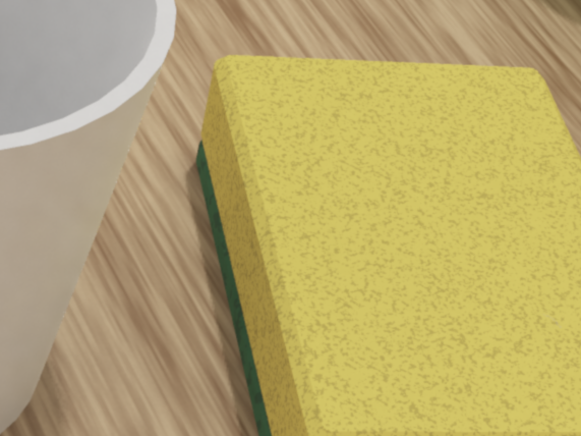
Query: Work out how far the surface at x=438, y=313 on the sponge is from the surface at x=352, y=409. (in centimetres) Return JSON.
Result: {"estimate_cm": 3.1}
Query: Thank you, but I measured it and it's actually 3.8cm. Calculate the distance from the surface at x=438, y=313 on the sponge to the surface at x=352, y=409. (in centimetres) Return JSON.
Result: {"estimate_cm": 3.8}
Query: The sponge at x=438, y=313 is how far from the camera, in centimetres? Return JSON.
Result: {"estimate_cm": 42.6}
